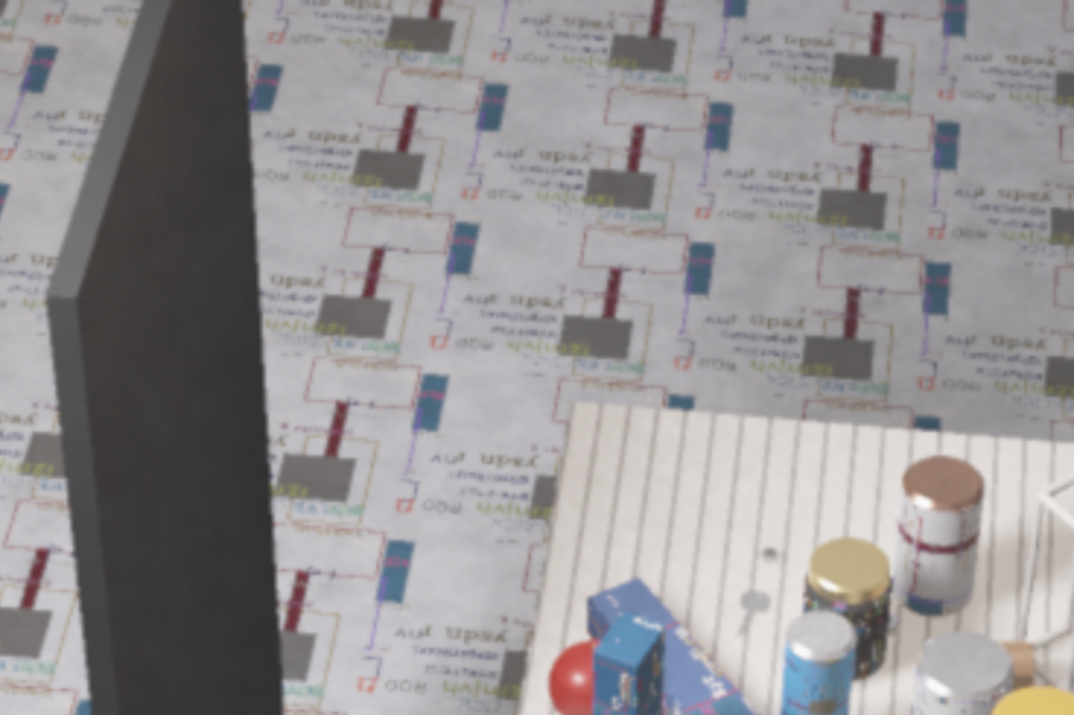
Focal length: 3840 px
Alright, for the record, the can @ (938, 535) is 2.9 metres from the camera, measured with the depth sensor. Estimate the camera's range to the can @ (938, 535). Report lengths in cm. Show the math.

Distance from the camera ≈ 290.0 cm (as stated)
No estimate is needed, so the answer is 290.0 cm.
